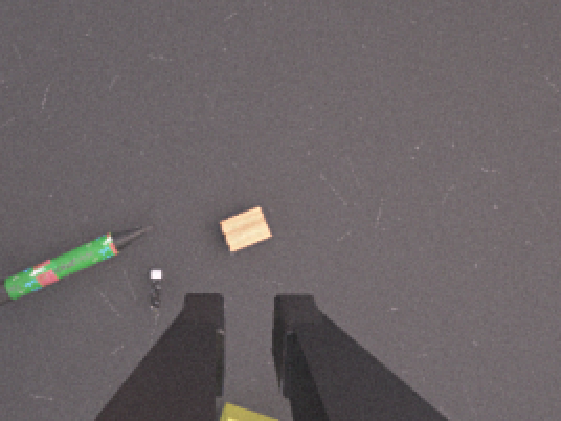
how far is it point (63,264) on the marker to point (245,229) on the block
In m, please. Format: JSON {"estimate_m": 0.143}
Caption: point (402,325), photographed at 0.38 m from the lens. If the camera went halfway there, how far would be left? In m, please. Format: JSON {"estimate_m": 0.19}
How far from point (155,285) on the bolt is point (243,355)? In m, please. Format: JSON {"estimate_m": 0.092}
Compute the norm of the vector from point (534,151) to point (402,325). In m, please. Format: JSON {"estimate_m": 0.185}
